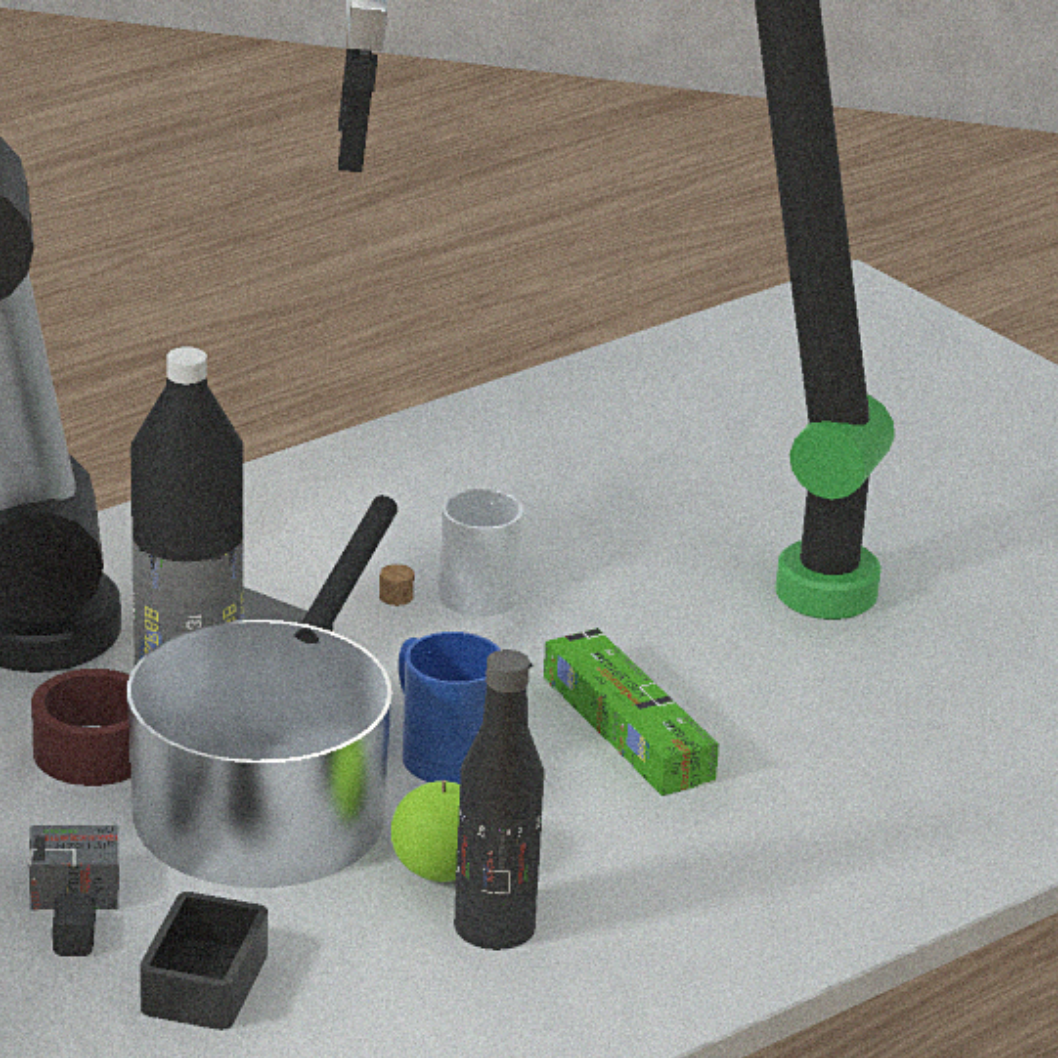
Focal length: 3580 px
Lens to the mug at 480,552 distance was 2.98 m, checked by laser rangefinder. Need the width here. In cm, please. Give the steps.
Distance: about 298.0 cm (your figure)
Opposite edges: (440, 550), (518, 553)
Size in pixels = sqrt((518 - 440)^2 + (553 - 550)^2) = 78 px
Actual size = distance * size in pixels / focal length = 298.0 * 78 / 3580 = 6.5 cm
